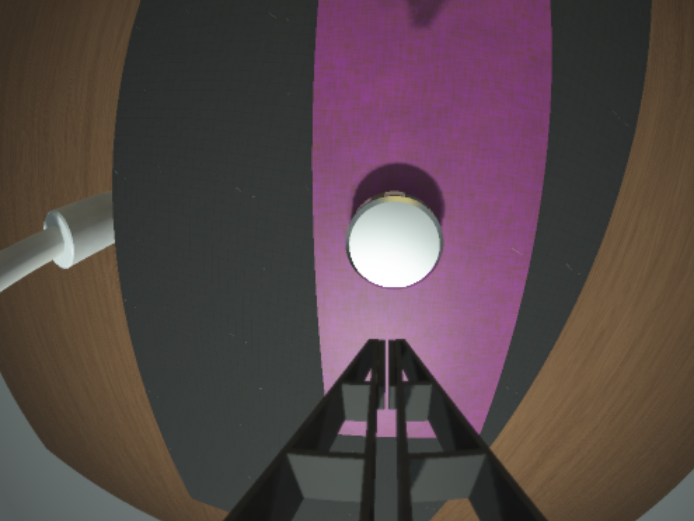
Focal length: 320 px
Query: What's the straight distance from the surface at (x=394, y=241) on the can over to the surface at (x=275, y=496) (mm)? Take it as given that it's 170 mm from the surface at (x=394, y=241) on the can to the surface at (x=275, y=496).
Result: 170 mm
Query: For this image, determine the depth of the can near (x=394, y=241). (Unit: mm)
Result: 196 mm
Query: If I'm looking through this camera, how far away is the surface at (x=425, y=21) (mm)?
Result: 165 mm
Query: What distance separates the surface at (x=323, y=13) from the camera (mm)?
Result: 171 mm
